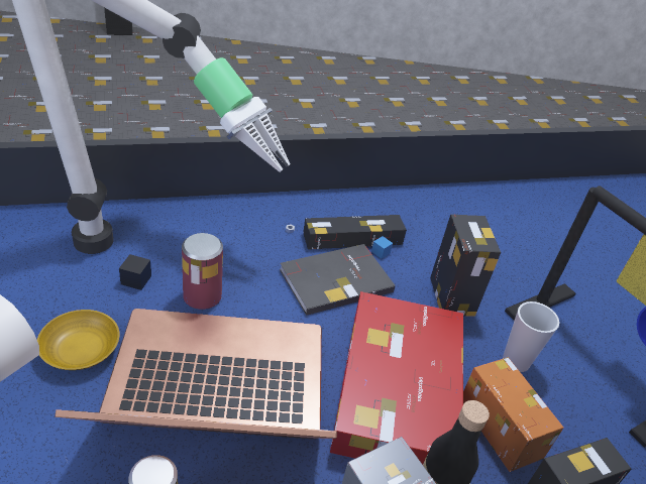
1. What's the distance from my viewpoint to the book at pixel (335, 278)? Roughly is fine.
46 inches.
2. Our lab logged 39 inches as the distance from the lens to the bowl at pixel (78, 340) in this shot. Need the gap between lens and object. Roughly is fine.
39 inches.
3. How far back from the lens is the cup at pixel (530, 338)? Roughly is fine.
39 inches.
